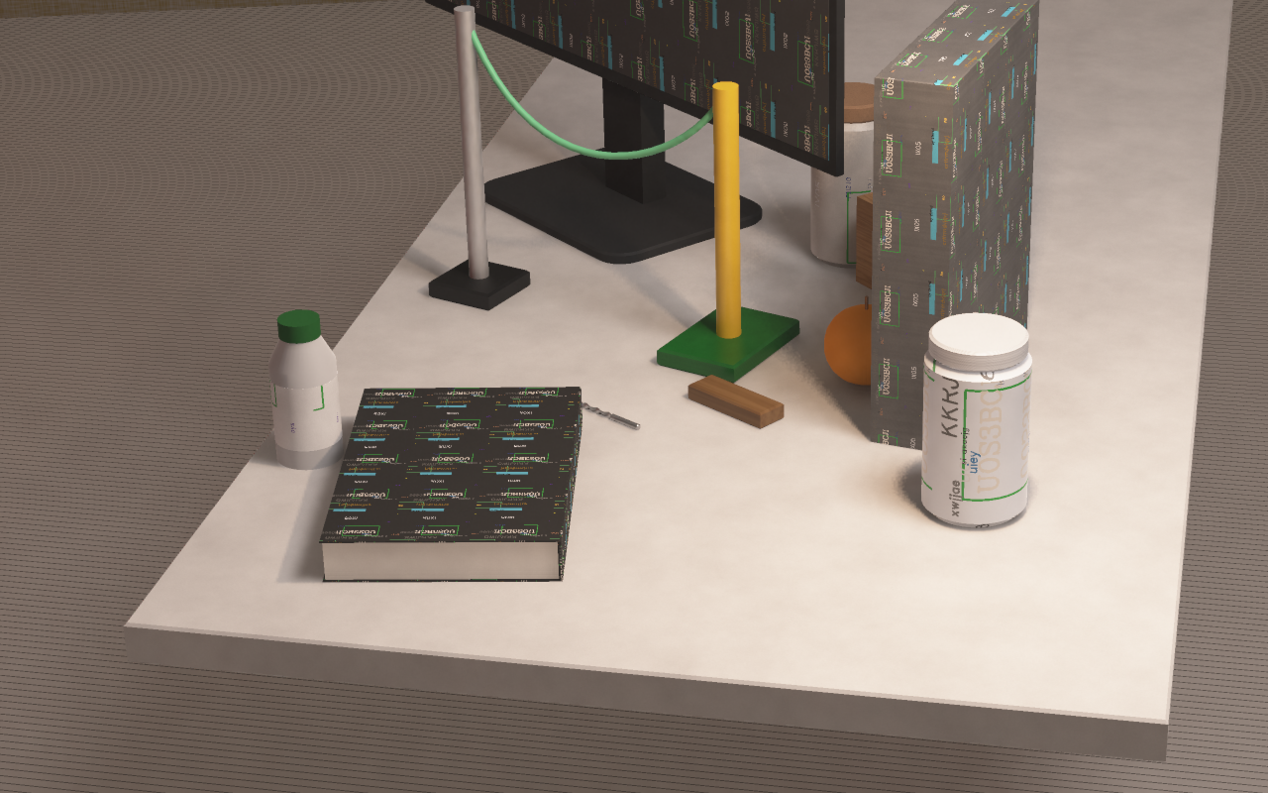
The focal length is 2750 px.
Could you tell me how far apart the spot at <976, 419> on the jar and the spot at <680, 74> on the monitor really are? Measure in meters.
0.56 m
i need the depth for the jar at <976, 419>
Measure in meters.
1.83 m
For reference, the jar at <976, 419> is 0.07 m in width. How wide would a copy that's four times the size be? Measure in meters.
0.28 m
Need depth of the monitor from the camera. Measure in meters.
2.26 m
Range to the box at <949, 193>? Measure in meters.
1.87 m
